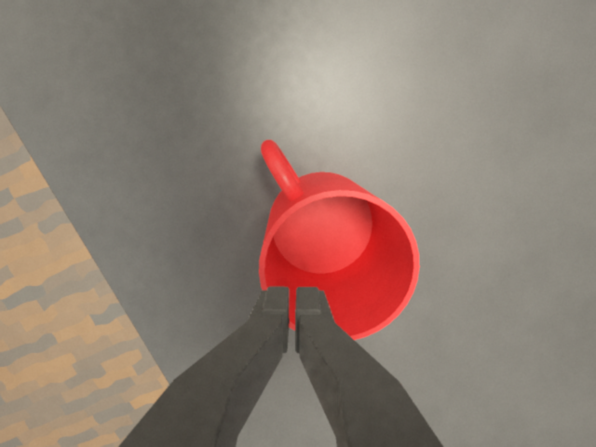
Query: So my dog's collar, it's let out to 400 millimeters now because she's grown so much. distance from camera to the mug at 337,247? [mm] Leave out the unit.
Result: 296
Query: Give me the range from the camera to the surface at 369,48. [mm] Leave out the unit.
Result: 265
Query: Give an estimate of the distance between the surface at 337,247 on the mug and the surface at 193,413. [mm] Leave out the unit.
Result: 237
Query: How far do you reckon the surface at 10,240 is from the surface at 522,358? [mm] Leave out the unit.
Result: 1515
